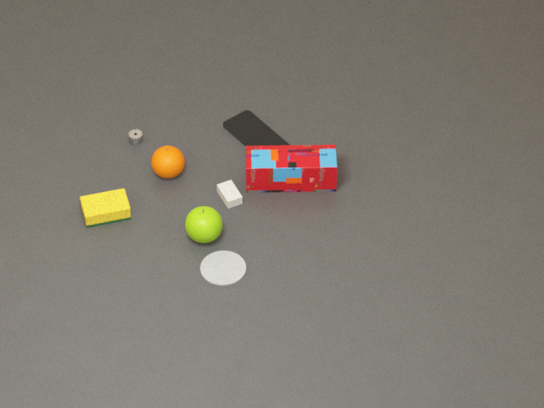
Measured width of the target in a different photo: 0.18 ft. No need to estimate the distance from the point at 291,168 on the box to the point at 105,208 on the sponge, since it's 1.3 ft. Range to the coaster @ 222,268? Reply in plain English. It's 10.4 ft away.
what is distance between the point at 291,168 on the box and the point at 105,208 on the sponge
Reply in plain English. It comes to 1.3 ft.
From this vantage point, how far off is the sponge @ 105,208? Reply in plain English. It's 10.7 ft away.
